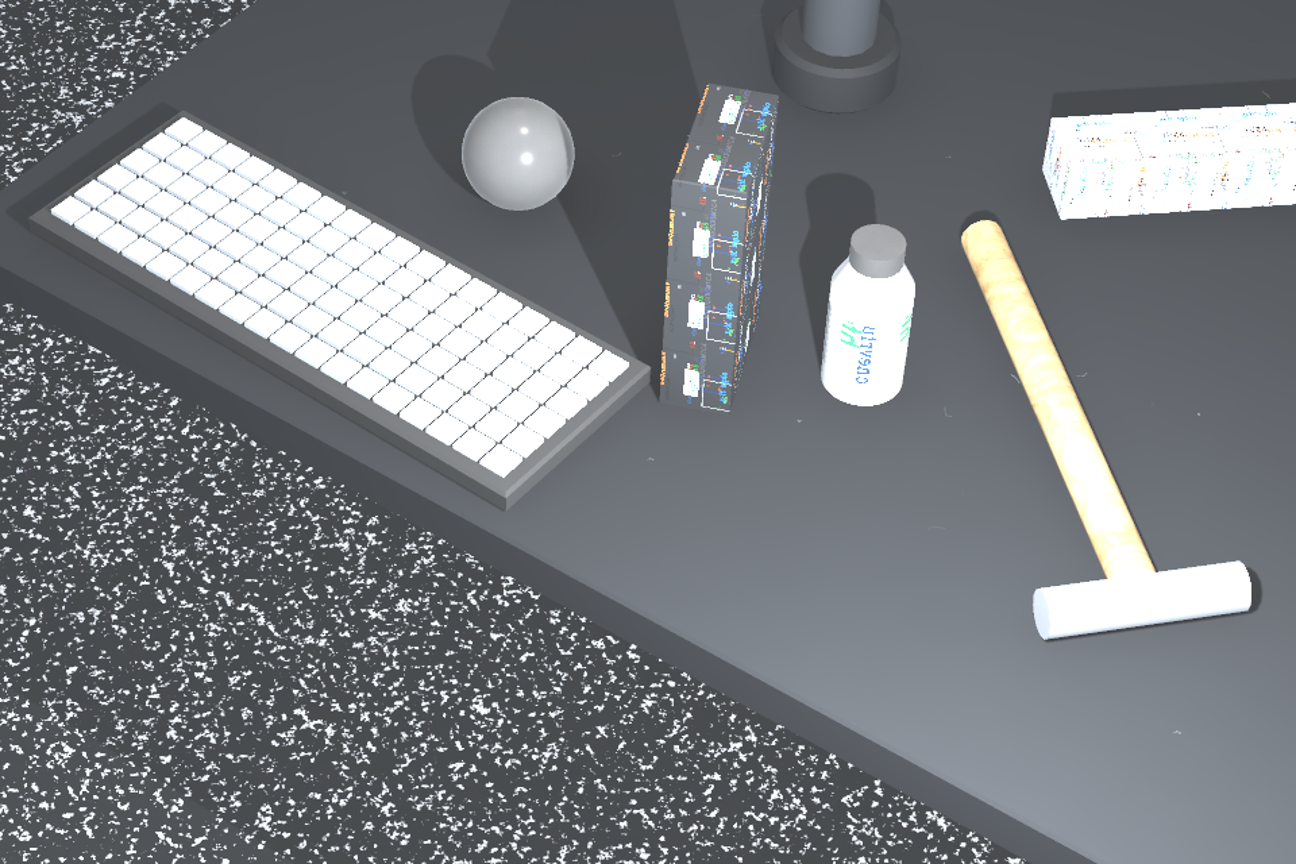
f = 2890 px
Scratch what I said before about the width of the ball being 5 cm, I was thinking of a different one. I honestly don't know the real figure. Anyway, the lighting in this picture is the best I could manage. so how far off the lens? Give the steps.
Real span ~ 6.5 cm
Opposite edges: (462, 153), (573, 153)
Apparent span = 573 - 462 = 111 px
Depth = focal length * real span / apparent span = 2890 * 6.5 / 111 = 169.2 cm
